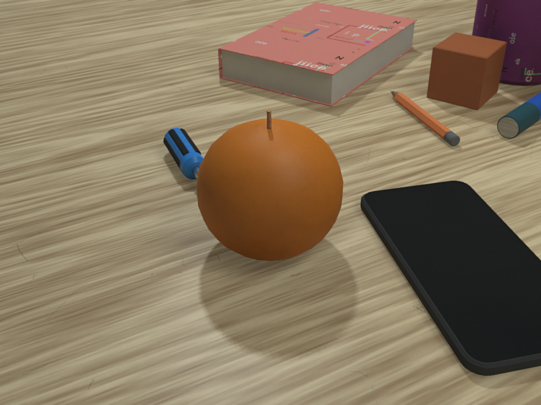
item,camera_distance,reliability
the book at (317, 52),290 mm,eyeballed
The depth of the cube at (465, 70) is 540 mm.
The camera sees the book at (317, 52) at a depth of 586 mm.
